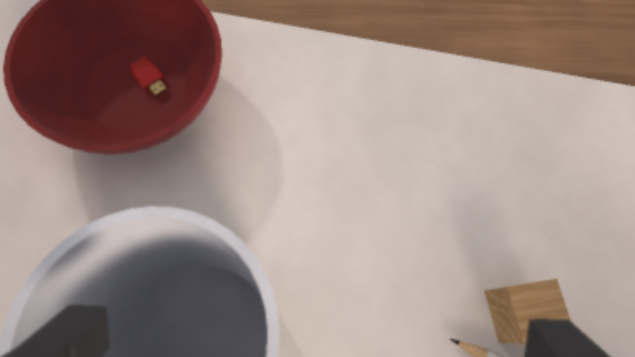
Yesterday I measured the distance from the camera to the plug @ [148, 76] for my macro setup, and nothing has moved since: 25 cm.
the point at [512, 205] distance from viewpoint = 25.6 cm
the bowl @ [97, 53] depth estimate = 25.4 cm
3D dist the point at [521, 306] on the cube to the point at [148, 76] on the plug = 22.6 cm
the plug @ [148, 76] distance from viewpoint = 25 cm
